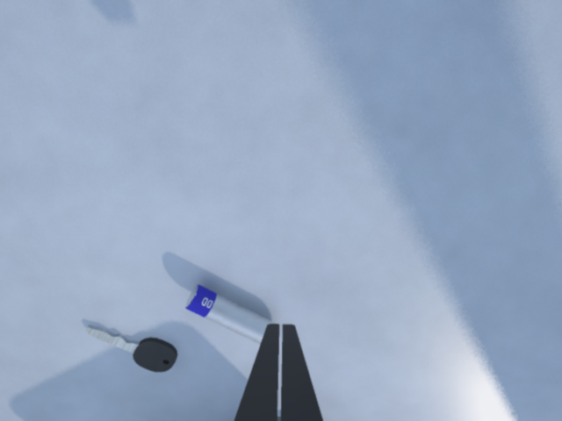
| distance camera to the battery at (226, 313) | 0.221 m. |
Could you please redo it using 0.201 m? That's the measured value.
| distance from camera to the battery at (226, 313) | 0.201 m. |
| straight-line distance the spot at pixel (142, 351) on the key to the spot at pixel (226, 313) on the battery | 0.061 m. |
